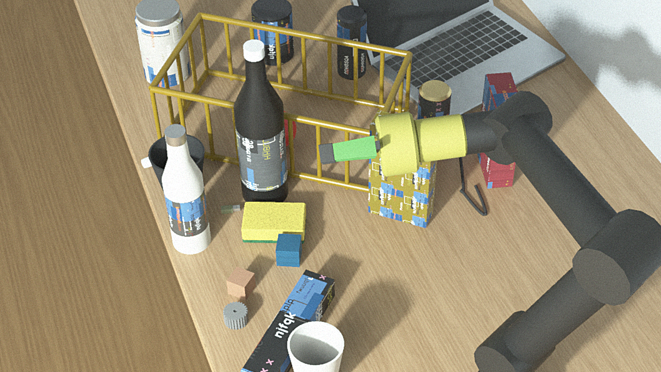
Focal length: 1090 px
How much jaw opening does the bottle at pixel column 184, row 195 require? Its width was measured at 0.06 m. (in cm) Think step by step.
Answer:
Real span = 6.0 cm (as stated)
There's nothing to calculate: the width is 6.0 cm.
